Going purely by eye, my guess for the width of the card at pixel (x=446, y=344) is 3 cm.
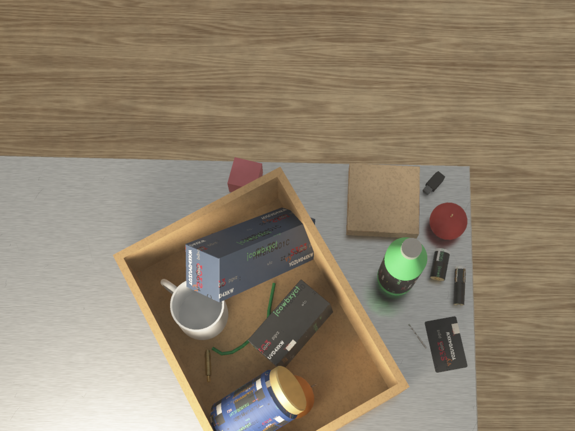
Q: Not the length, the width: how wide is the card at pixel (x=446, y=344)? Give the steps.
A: Distance from the camera ≈ 146.9 cm
Edge pixels: (430, 347), (461, 340)
Size in pixels = sqrt((461 - 430)^2 + (347 - 340)^2) = 32 px
Focal length ≈ 890 px
Actual size = distance from the camera * size in pixels / focal length = 146.9 * 32 / 890 = 5.3 cm
